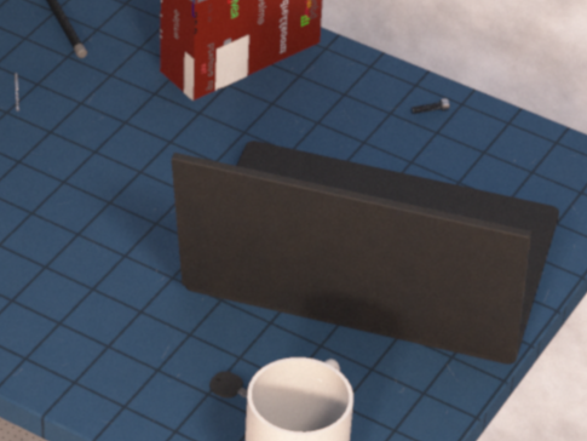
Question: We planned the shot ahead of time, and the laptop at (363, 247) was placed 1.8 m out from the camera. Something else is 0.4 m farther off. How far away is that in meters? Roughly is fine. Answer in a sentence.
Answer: It works out to 2.2 m.

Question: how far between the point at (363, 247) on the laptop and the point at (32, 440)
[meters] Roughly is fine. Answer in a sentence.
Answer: The vector from the point at (363, 247) on the laptop to the point at (32, 440) has a length of 0.9 m.

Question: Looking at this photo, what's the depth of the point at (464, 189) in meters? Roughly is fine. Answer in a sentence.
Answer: The camera depth at the point at (464, 189) is 2 m.

